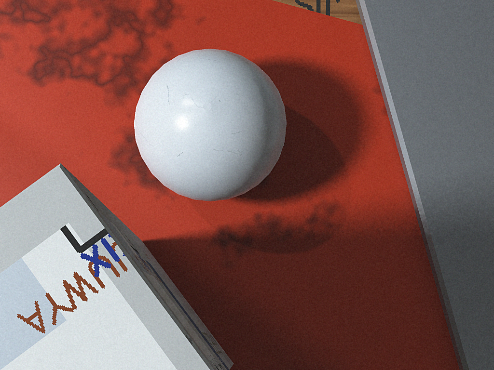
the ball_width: 0.065 m
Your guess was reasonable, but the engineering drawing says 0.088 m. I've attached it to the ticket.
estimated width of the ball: 0.088 m
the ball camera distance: 0.514 m
